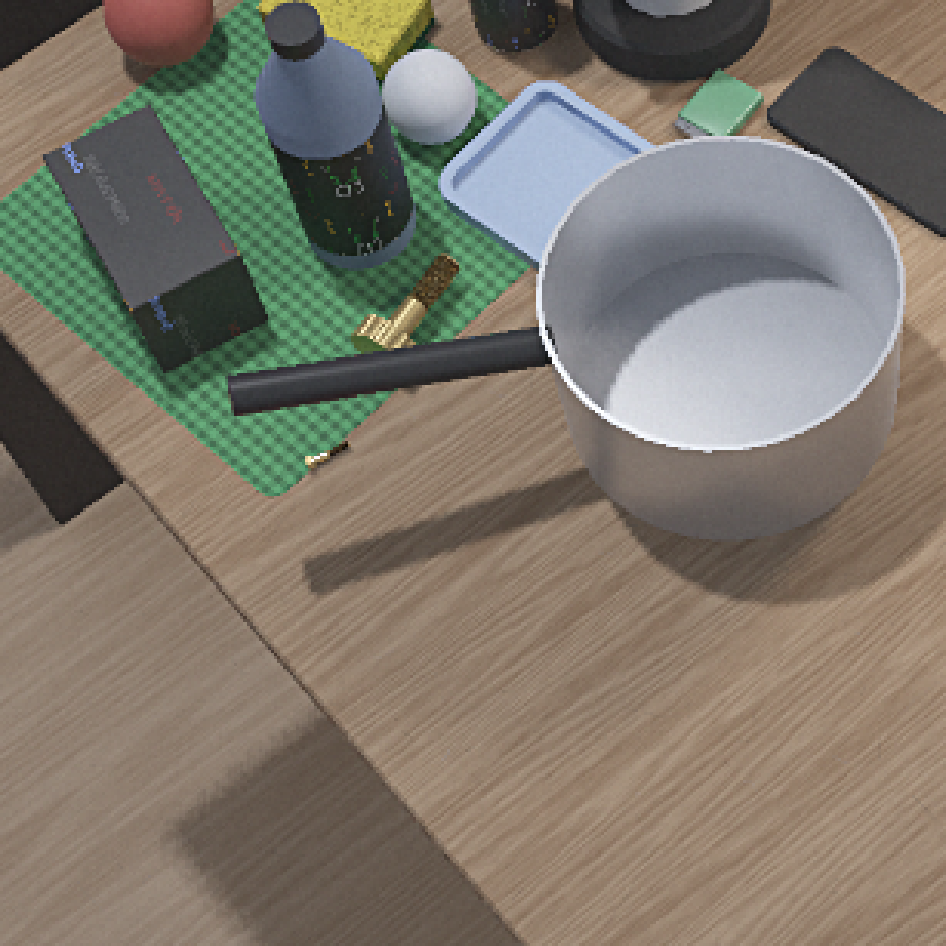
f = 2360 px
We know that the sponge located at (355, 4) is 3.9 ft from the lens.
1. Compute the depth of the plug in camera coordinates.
~3.9 ft
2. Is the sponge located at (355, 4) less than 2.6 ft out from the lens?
No
